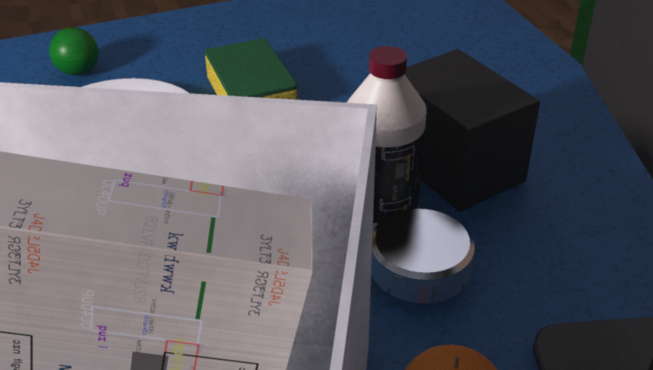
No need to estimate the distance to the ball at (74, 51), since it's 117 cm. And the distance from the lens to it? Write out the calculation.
Depth ≈ 117.0 cm, as given
So the depth is 117.0 cm.
